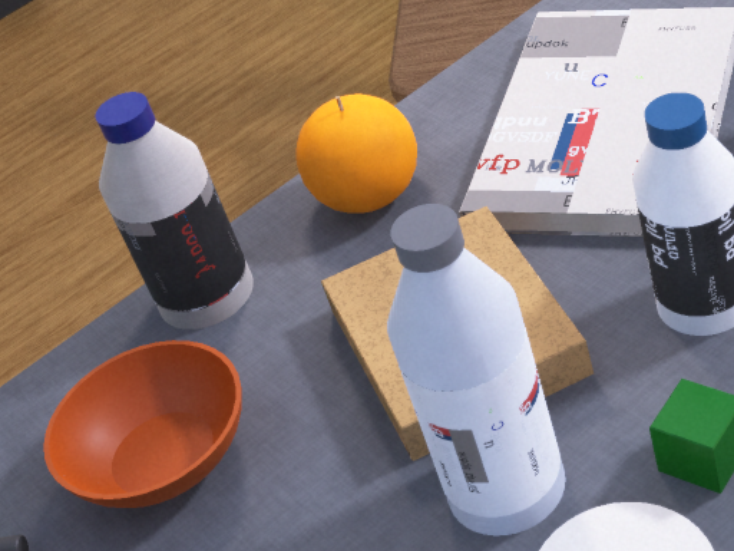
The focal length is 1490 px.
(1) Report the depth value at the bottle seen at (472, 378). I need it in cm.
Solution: 66.2cm.
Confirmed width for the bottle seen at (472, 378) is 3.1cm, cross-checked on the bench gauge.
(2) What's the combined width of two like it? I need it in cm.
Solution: 6.2cm.
